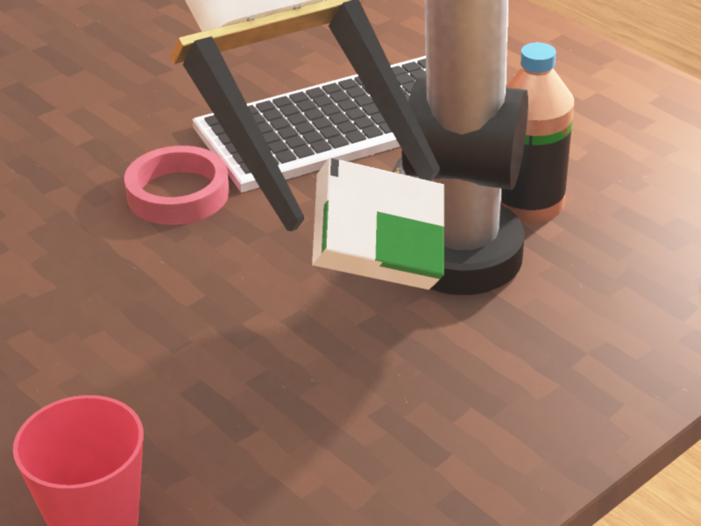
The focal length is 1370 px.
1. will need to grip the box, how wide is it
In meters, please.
0.077 metres
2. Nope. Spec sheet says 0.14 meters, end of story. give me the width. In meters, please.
0.14 metres
